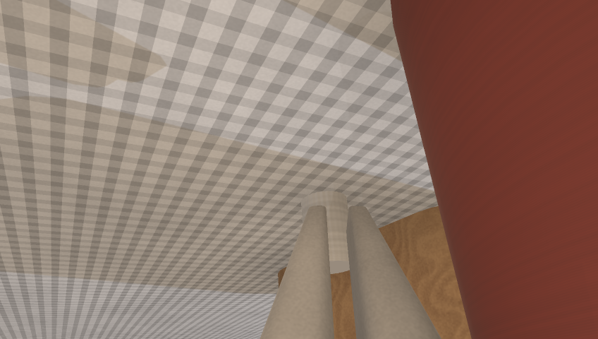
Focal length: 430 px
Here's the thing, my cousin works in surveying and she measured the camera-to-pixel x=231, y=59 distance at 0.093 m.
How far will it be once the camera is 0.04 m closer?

0.053 m

